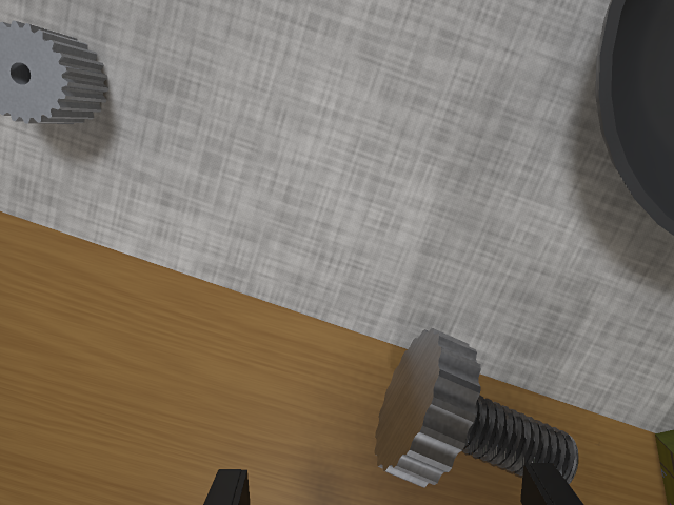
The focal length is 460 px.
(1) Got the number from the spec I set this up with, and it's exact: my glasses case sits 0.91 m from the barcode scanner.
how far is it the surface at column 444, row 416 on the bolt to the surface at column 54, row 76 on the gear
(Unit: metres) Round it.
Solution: roughly 0.15 m
